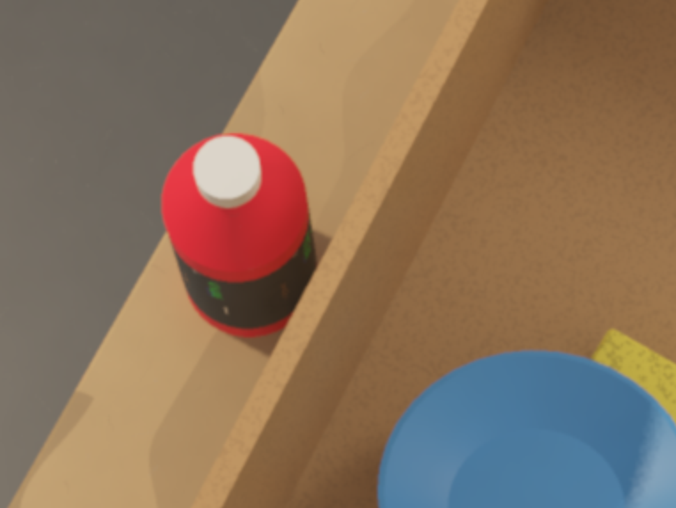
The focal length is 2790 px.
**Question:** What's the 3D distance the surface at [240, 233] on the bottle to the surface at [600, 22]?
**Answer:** Approx. 0.3 m.

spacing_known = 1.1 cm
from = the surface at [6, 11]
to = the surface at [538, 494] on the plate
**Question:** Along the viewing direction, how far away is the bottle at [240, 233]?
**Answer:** Approx. 1.3 m.

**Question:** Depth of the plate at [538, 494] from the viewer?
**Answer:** Approx. 1.3 m.

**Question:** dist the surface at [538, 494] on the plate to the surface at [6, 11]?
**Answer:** It looks closer to 1.1 m, so I'd double-check that 1.1 cm.

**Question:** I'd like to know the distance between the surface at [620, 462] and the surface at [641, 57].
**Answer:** Approx. 0.2 m.

